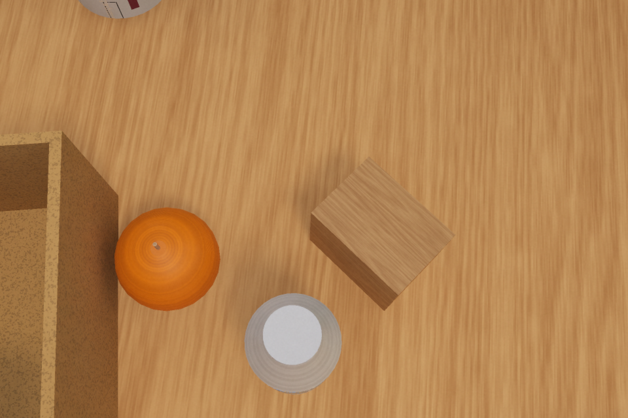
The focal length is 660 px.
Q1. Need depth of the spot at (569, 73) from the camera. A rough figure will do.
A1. 52 cm

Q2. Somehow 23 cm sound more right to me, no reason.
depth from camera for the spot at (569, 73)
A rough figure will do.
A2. 52 cm

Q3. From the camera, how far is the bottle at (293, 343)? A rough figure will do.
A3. 34 cm

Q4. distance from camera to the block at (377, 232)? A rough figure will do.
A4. 41 cm

